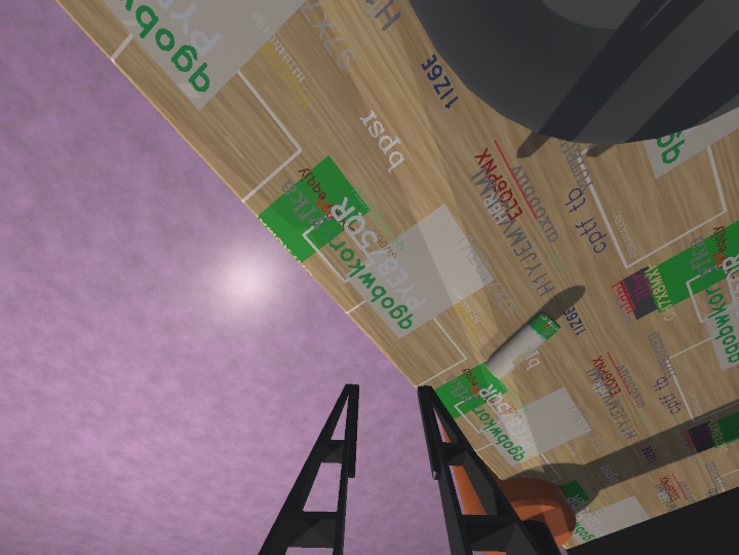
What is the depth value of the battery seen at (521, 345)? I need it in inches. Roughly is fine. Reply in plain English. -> The camera is 8 inches from the battery seen at (521, 345).
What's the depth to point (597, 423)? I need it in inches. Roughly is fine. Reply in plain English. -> 9 inches.
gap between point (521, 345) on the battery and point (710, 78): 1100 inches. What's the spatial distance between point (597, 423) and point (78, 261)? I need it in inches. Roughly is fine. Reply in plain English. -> Looks like 48 inches.
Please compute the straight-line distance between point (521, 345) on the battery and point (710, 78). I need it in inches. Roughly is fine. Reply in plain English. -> It looks closer to 6 inches, so I'd double-check that 1100 inches.
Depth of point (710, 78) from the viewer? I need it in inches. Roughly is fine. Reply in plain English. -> Roughly 5 inches from the viewpoint.
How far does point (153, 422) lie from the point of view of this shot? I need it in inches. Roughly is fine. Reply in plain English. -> About 46 inches.
